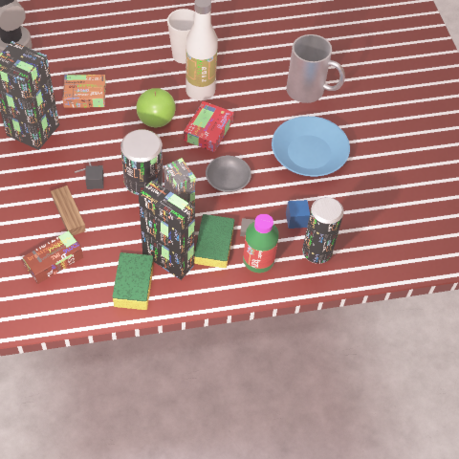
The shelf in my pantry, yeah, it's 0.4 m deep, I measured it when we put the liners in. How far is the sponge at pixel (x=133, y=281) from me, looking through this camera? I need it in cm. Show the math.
Real size ~ 9.5 cm
Opposite edges: (129, 307), (136, 254)
Size in pixels = sqrt((136 - 129)**2 + (307 - 254)**2) = 53 px
Focal length ~ 850 px
Depth = focal length * real size / size in pixels = 850 * 9.5 / 53 = 152.4 cm
